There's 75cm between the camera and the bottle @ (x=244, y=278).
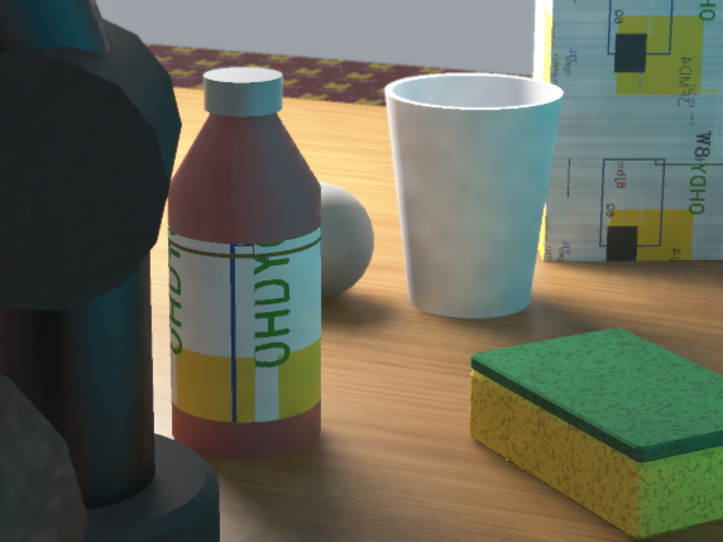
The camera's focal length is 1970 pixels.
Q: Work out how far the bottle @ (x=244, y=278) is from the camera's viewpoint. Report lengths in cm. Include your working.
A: Distance ≈ 75.0 cm (from the question)
Answer: 75.0 cm
